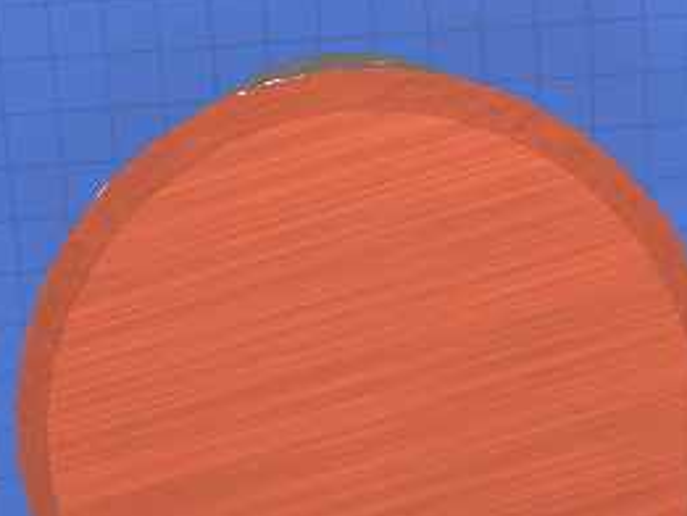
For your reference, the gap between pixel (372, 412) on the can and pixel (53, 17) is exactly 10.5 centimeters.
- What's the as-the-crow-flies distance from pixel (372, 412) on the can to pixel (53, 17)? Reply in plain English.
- It comes to 10.5 centimeters.
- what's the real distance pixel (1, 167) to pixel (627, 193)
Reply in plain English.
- I get 11.4 centimeters.
